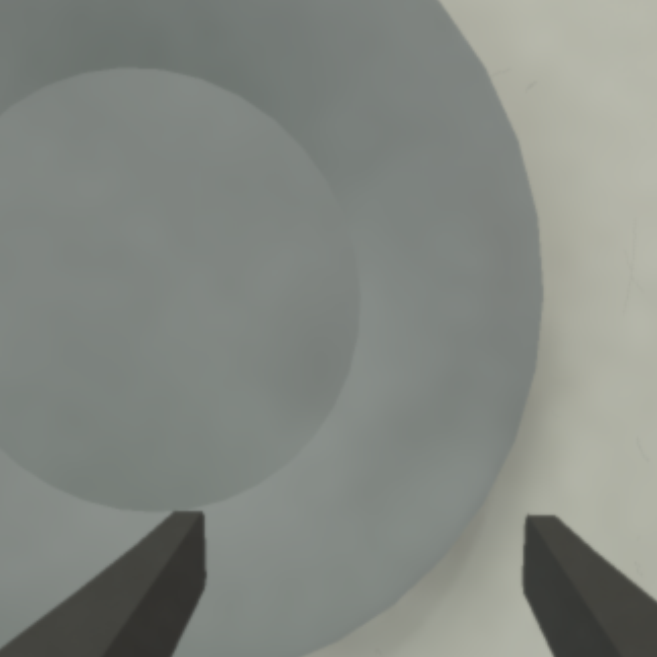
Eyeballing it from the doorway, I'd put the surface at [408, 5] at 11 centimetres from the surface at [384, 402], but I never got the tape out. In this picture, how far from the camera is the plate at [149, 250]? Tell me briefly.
Depth: 17.3 centimetres.

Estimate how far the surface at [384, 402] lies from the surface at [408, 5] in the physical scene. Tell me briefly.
10.3 centimetres or so.

